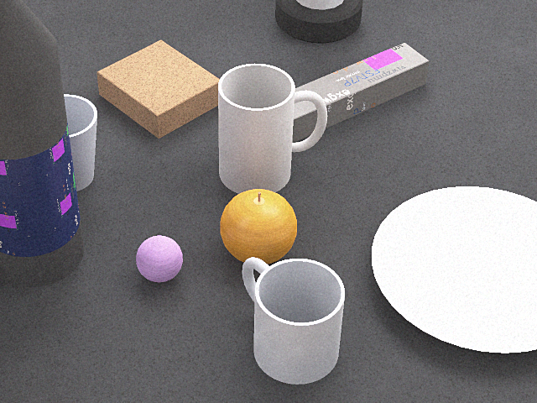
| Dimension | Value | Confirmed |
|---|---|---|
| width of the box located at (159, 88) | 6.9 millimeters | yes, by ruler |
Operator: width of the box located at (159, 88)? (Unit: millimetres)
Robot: It looks closer to 108 millimeters, so I'd double-check that 6.9 millimeters.
